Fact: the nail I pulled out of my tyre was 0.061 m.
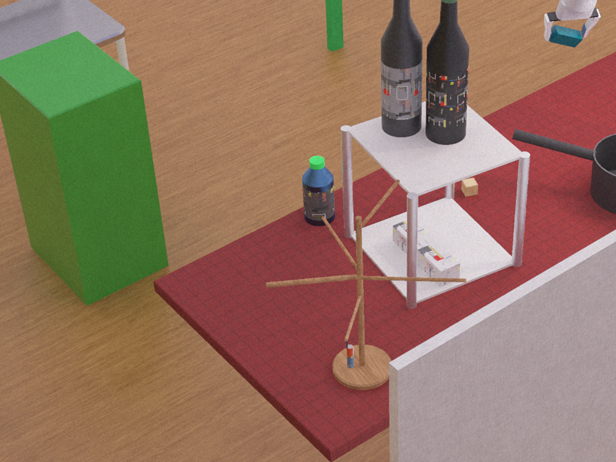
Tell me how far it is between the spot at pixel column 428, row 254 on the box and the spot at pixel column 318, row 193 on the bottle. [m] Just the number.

0.26

